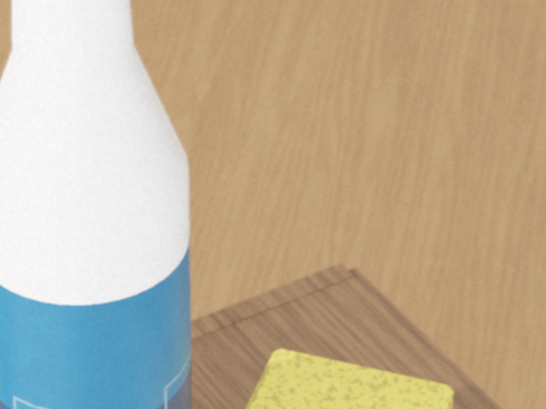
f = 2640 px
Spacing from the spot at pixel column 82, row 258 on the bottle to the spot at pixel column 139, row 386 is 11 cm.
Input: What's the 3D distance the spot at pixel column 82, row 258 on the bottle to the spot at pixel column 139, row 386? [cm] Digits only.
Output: 11
